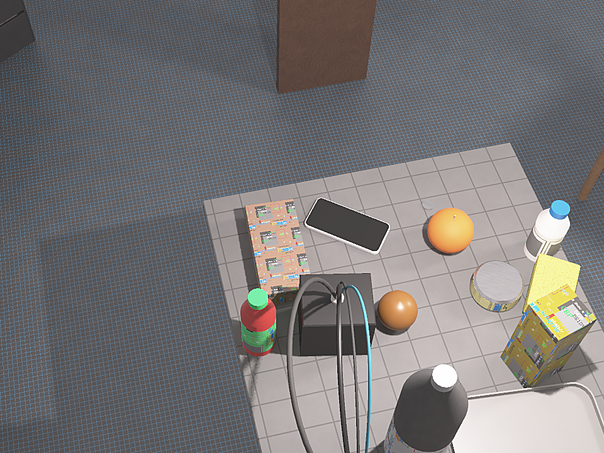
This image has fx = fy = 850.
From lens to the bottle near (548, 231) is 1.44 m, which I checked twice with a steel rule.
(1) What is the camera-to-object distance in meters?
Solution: 1.44 m
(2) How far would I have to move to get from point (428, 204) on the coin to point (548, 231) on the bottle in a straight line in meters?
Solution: 0.23 m
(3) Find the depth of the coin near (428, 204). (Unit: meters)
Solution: 1.58 m
